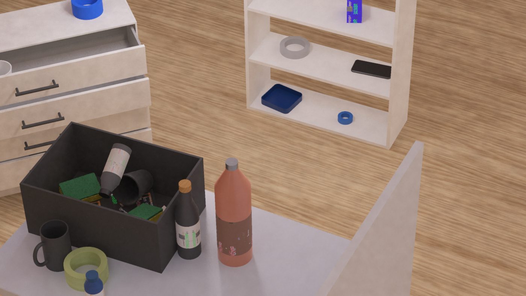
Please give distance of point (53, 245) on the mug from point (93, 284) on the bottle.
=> Approximately 0.6 ft
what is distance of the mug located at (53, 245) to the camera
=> Approximately 10.2 ft
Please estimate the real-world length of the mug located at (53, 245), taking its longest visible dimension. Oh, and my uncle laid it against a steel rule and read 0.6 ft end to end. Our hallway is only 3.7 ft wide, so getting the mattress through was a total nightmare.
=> 0.6 ft
